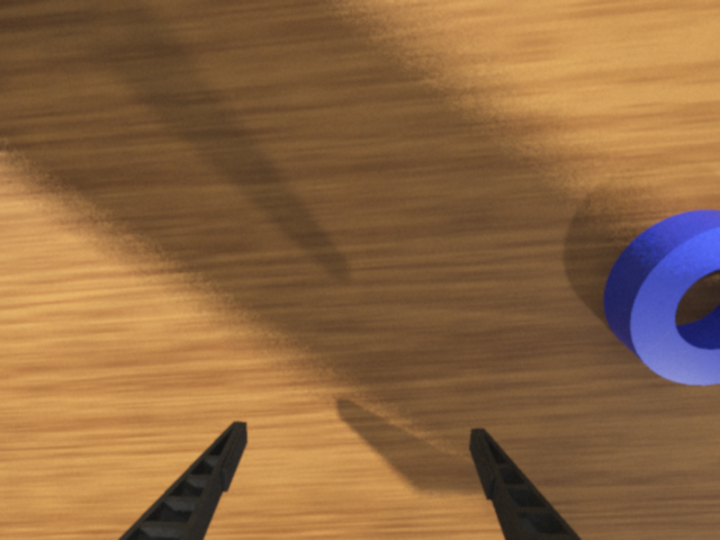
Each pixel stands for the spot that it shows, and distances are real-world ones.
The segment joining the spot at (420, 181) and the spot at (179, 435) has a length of 16 centimetres.
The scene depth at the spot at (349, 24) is 14 centimetres.
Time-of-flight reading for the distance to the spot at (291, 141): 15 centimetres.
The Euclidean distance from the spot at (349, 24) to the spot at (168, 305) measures 12 centimetres.
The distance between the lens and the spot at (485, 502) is 20 centimetres.
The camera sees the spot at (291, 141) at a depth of 15 centimetres.
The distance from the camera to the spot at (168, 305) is 17 centimetres.
